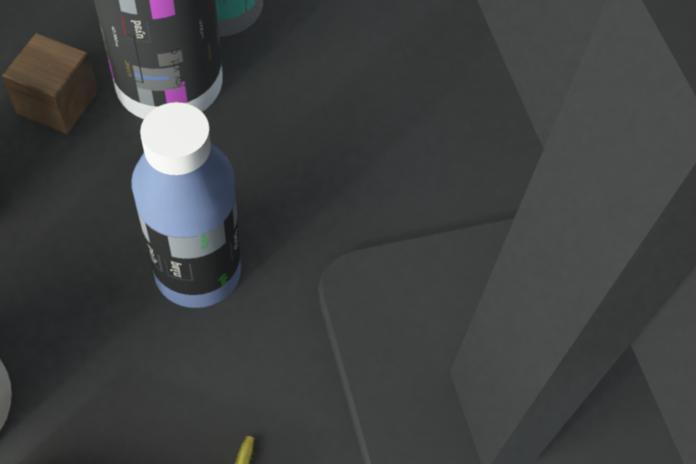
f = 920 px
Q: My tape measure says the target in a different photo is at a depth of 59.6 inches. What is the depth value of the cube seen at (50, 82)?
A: 21.1 inches
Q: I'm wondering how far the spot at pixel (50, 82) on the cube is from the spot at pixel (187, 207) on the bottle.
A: 6.5 inches
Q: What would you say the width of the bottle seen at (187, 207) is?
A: 1.8 inches
